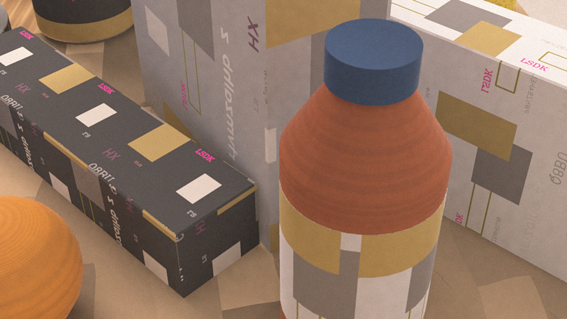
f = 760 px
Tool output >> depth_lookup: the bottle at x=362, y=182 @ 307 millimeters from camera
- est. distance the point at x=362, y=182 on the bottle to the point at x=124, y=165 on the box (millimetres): 180
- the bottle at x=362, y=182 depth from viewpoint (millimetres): 307
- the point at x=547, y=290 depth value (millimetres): 430
